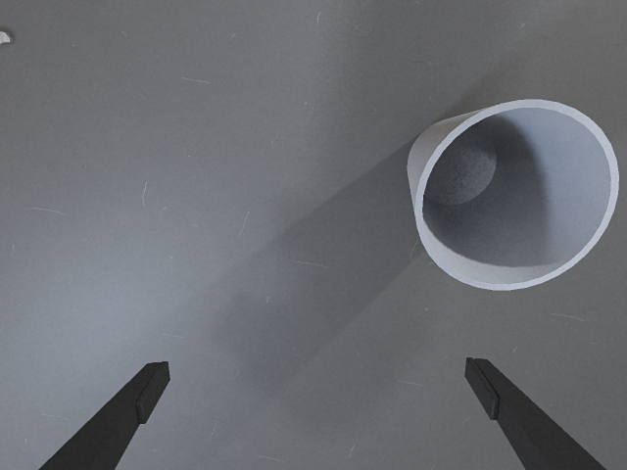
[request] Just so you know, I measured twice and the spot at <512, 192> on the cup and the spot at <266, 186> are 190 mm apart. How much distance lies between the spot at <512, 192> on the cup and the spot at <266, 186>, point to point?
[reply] 190 mm
